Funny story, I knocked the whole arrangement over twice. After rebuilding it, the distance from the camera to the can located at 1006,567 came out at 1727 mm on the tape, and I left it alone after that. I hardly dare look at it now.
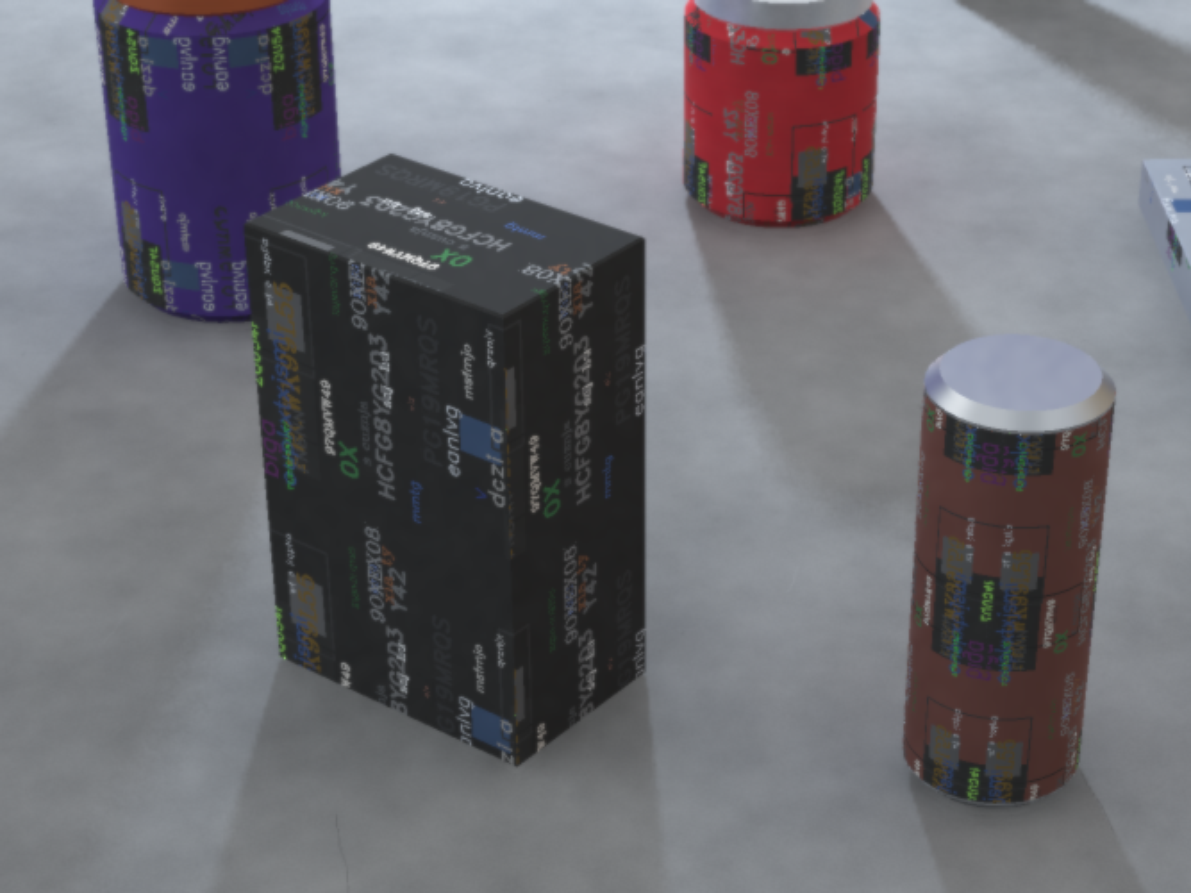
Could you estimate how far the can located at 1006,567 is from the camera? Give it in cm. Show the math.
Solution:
Depth ≈ 172.7 cm (as stated)
So the depth is 172.7 cm.
